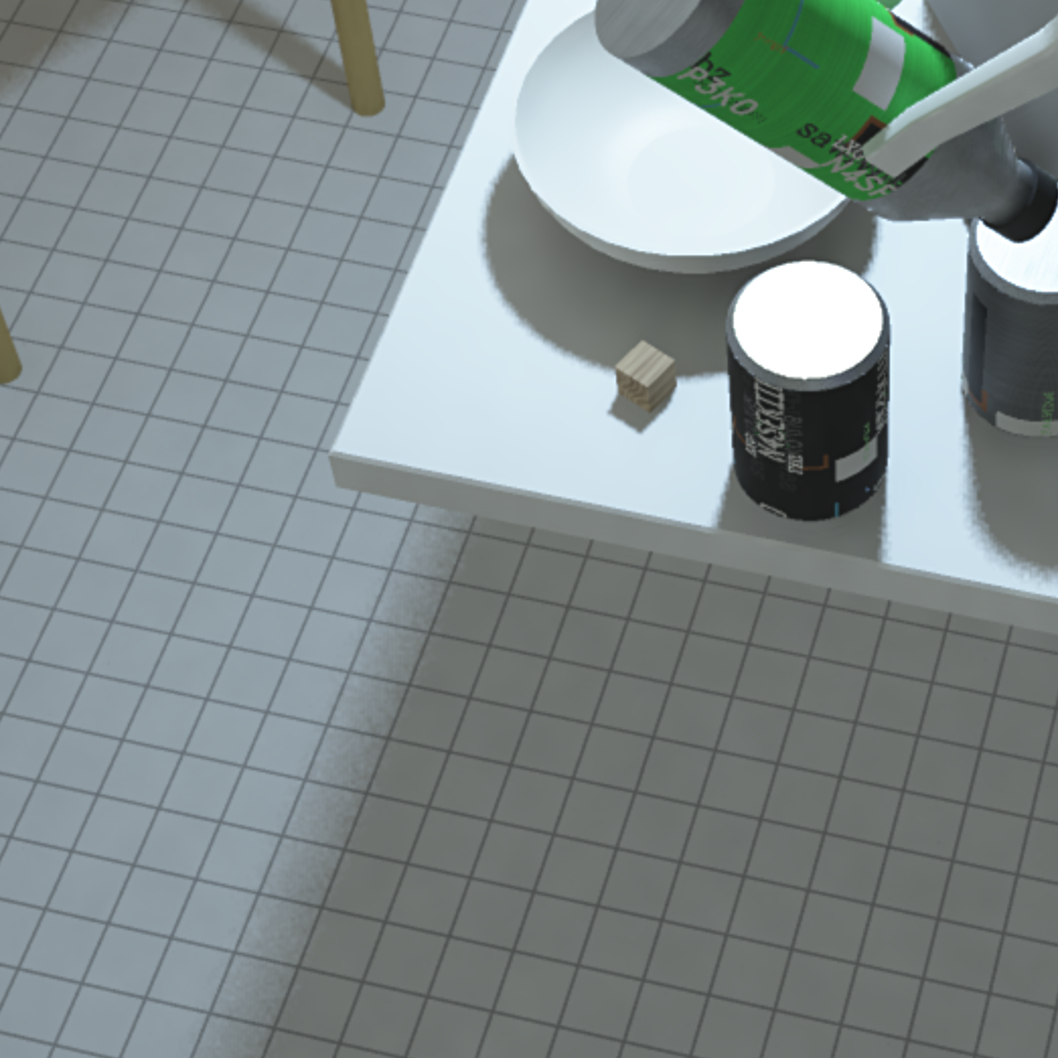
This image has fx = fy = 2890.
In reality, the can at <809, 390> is 7.1cm wide.
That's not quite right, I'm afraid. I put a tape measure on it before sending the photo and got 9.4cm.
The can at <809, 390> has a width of 9.4cm.
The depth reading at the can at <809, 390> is 168.9cm.
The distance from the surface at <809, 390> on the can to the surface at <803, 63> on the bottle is 41.2cm.
